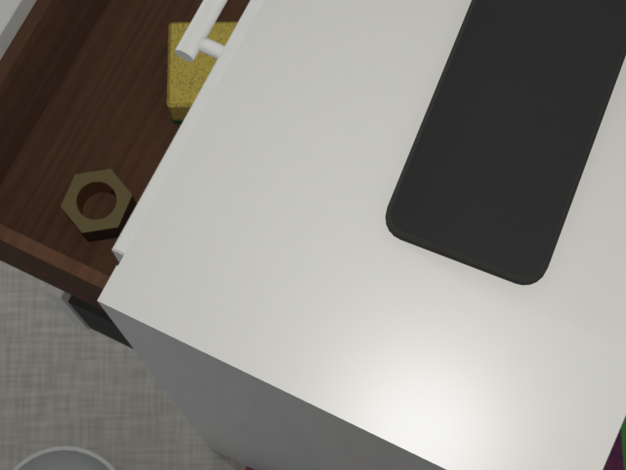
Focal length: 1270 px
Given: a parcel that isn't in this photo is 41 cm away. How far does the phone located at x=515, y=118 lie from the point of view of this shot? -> 56.4 cm
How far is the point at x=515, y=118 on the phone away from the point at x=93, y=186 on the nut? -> 32.8 cm
